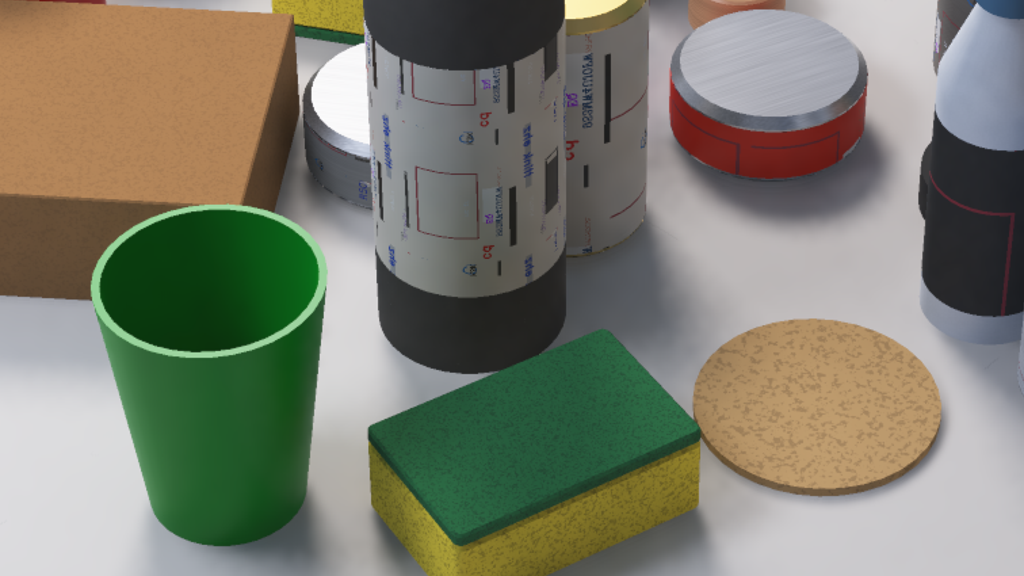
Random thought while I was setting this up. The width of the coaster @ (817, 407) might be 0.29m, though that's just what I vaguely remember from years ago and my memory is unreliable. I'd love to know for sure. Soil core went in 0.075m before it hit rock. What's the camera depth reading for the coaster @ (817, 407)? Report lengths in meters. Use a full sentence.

The camera depth at the coaster @ (817, 407) is 1.26m.

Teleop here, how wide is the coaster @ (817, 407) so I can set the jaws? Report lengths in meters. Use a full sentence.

The physical width of the coaster @ (817, 407) comes out to 0.1m.

